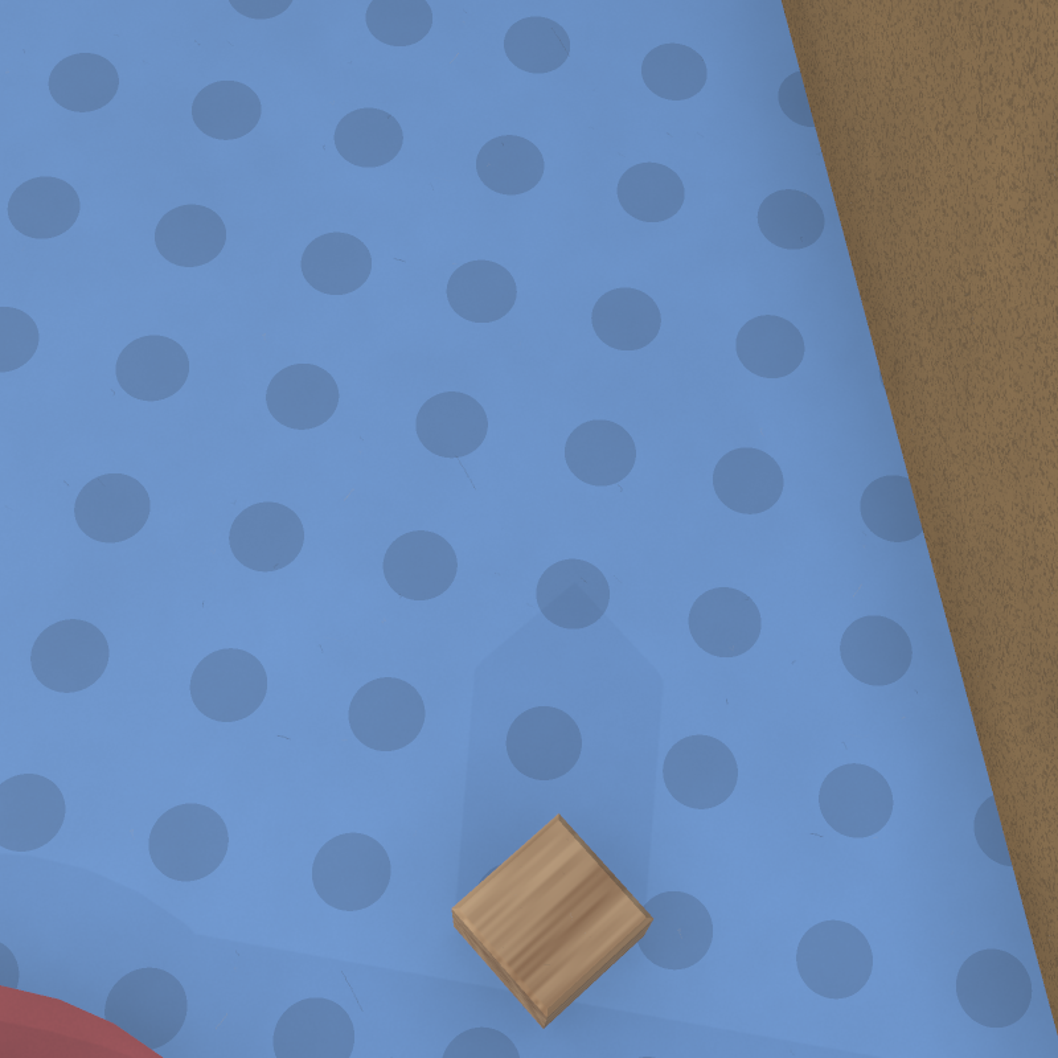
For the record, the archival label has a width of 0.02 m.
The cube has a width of 0.039 m.
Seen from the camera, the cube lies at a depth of 0.497 m.
